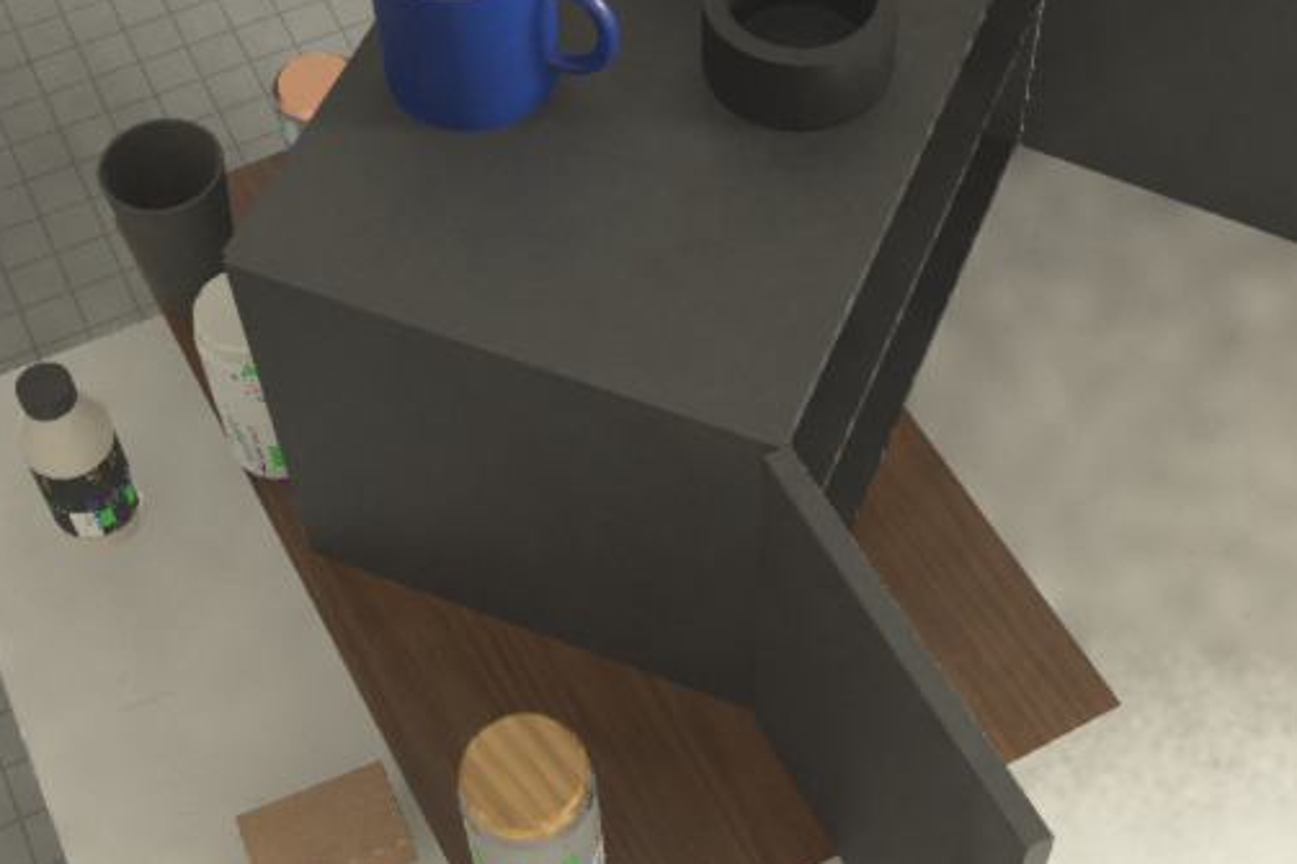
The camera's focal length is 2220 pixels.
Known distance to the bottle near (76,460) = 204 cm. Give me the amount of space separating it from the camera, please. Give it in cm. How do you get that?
Distance from the camera ≈ 204.0 cm (your figure)
Answer: 204.0 cm
